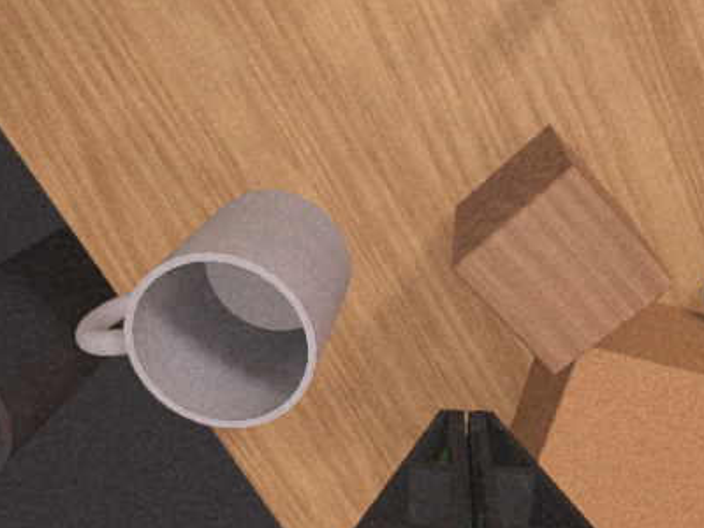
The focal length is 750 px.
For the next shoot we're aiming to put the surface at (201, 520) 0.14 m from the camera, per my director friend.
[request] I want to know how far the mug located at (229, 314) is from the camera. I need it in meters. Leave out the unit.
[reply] 0.36
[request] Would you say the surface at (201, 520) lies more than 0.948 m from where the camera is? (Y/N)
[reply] Y
